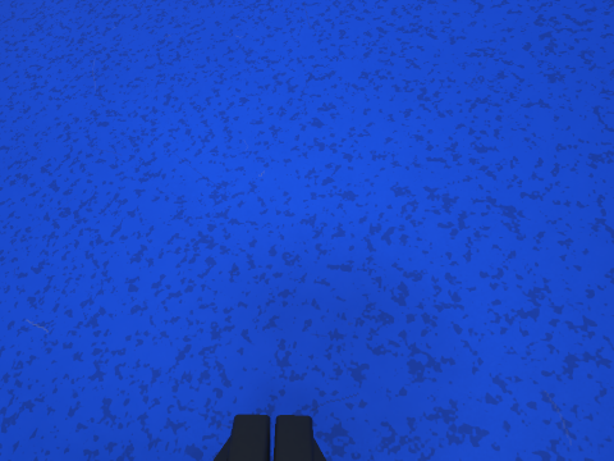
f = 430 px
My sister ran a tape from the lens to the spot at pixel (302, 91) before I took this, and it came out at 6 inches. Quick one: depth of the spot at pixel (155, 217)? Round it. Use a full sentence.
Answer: The depth at the spot at pixel (155, 217) is 5 inches.
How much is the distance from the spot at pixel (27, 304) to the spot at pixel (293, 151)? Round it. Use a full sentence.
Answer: The segment joining the spot at pixel (27, 304) and the spot at pixel (293, 151) has a length of 4 inches.
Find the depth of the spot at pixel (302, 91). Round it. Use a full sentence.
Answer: The depth at the spot at pixel (302, 91) is 6 inches.
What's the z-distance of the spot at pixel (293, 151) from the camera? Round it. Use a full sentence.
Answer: The camera sees the spot at pixel (293, 151) at a depth of 5 inches.
